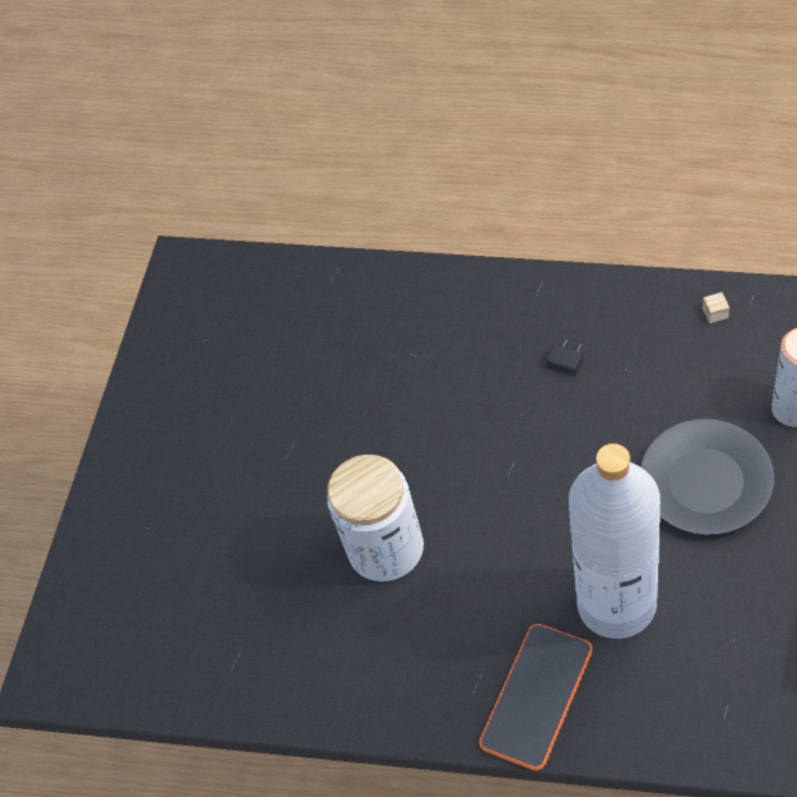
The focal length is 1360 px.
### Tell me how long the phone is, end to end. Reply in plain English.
Maybe 0.15 metres.

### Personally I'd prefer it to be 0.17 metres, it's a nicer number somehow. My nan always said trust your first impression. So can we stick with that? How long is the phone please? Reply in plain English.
close to 0.15 metres

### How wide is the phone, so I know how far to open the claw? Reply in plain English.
roughly 0.07 metres

